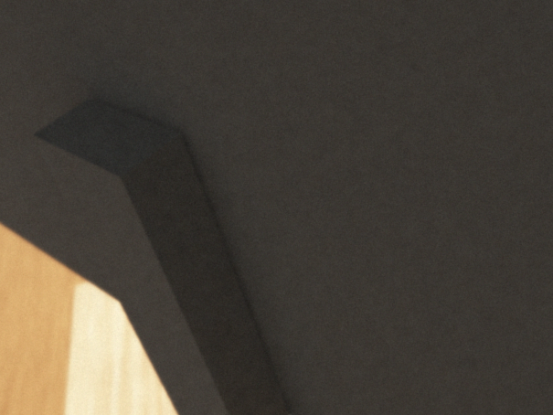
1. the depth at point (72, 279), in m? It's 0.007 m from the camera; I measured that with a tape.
About 1.737 m, going by the photo. Is 0.007 m a typo?
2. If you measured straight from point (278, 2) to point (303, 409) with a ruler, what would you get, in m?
approx. 0.198 m
